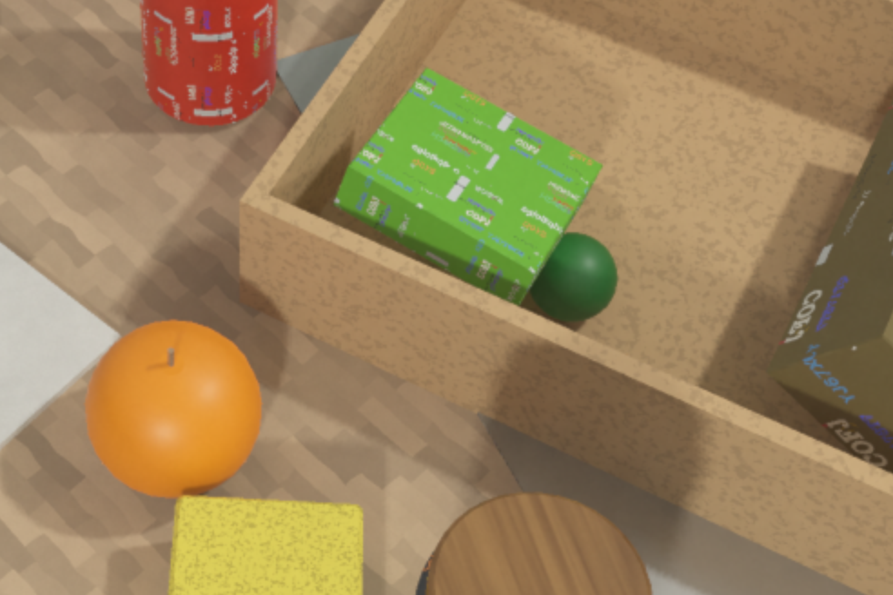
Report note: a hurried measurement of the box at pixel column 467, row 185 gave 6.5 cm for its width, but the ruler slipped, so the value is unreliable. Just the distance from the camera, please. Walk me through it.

Actual size ≈ 8.9 cm
Edges: (376, 133), (559, 237)
Size in the image = √((559 − 376)² + (237 − 133)²) = 210 px
Focal length ≈ 1900 px
Depth = focal length × actual size / size in the image = 1900 × 8.9 / 210 = 80.5 cm
